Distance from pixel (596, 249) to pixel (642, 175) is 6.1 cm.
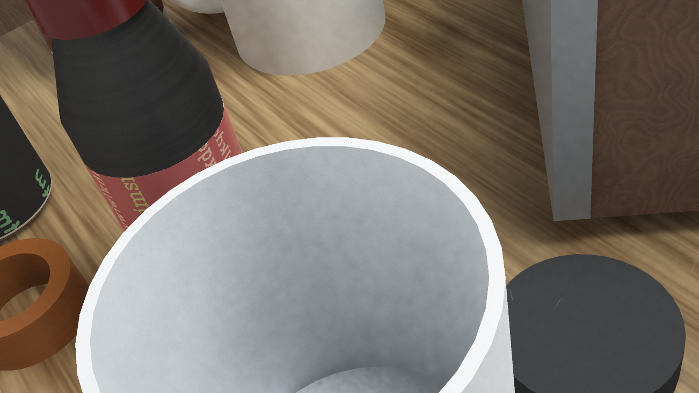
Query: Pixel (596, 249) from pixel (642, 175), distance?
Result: 6.1 cm.
